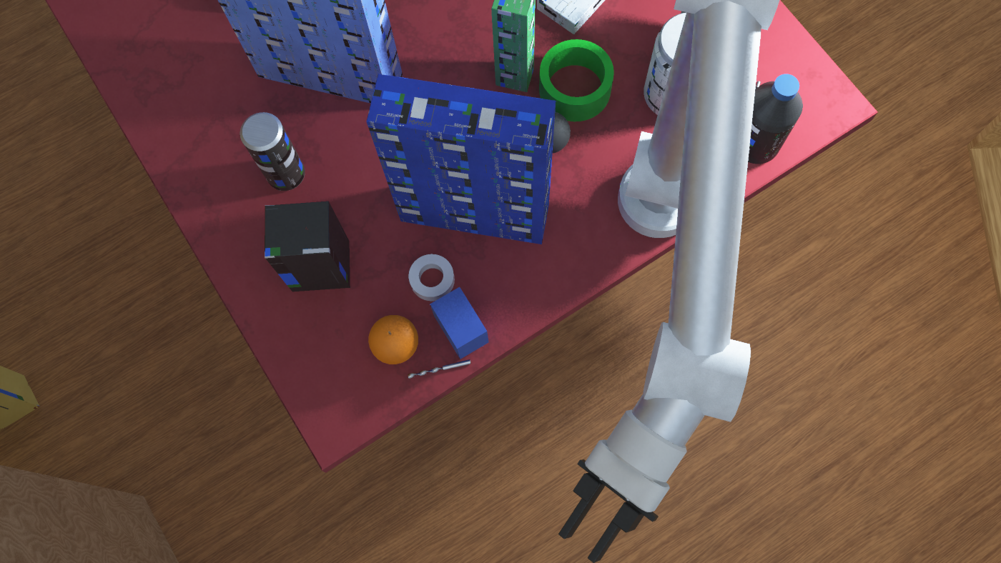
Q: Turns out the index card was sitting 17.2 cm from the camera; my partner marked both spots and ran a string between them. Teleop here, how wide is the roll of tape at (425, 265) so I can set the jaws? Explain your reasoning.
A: Depth ≈ 123.0 cm
Edge pixels: (409, 277), (454, 277)
Span in pixels = 454 − 409 = 45 px
Focal length ≈ 950 px
Physical span = depth × span in pixels / focal length = 123.0 × 45 / 950 = 5.8 cm
